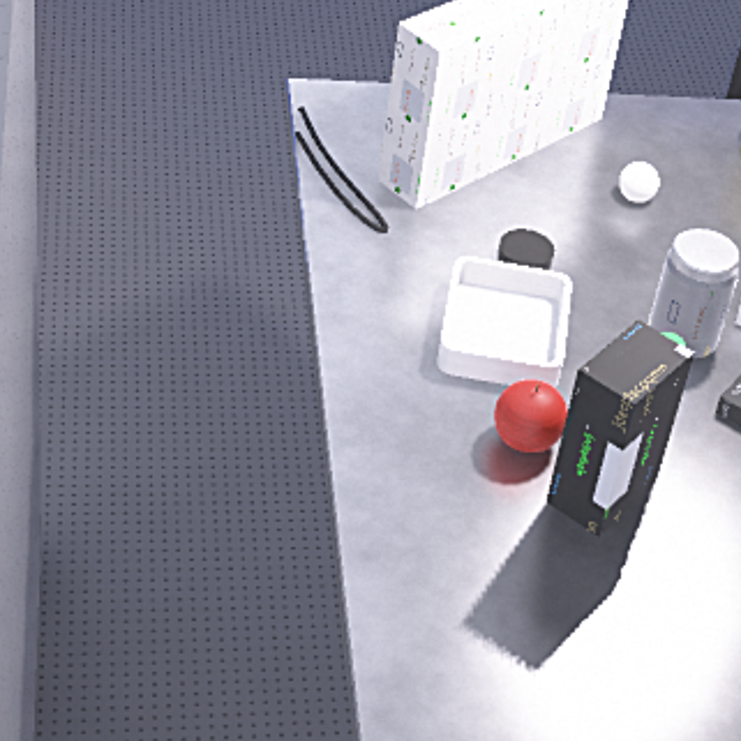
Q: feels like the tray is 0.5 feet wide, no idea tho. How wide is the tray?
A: 0.4 feet.
